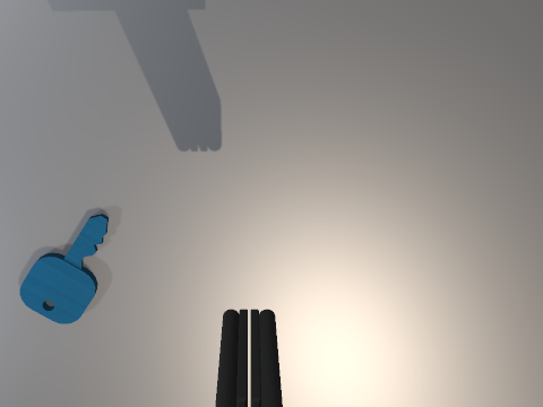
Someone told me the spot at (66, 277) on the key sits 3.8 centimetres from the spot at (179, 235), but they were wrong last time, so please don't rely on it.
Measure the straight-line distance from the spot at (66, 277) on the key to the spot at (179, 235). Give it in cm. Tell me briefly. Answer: Roughly 4 centimetres.
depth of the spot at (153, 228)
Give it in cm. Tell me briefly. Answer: The camera is 17.6 centimetres from the spot at (153, 228).
